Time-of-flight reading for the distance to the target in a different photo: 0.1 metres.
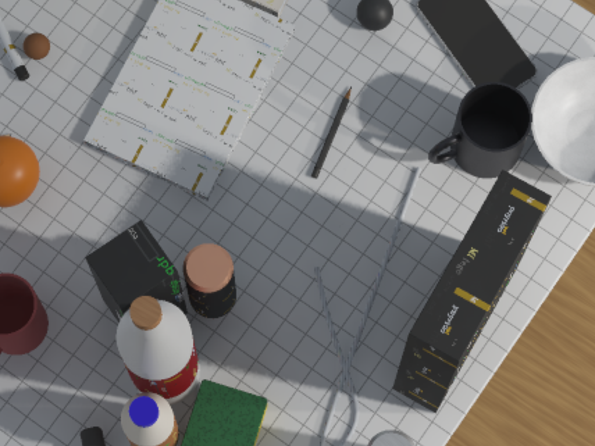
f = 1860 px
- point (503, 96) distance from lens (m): 2.1
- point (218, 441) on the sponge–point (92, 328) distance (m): 0.2
